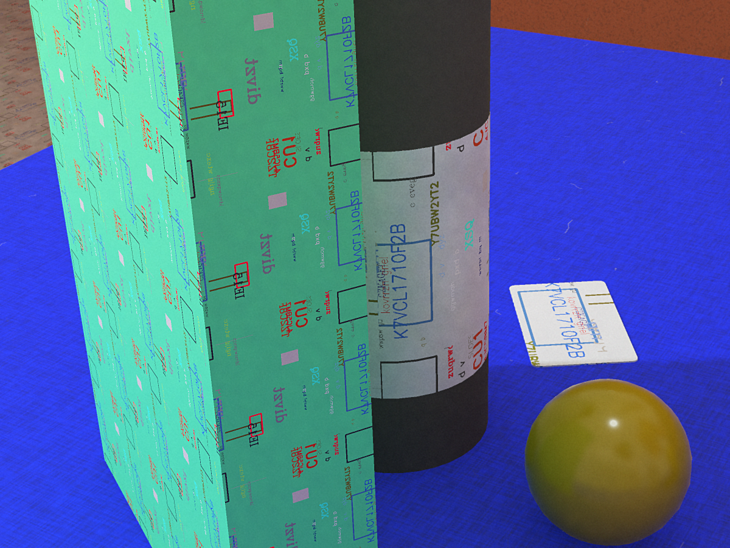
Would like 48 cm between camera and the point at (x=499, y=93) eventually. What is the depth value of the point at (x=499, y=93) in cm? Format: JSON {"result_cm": 100.1}
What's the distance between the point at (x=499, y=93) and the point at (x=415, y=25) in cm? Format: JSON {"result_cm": 53.1}
